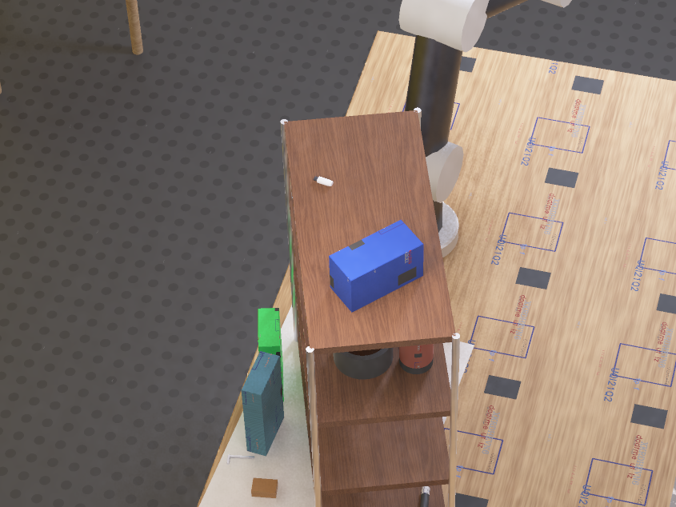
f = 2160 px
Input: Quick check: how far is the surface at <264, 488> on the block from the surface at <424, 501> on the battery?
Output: About 27 centimetres.
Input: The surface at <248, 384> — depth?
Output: Roughly 360 centimetres.
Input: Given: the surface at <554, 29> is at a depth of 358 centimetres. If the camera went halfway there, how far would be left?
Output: That comes to 179 centimetres.
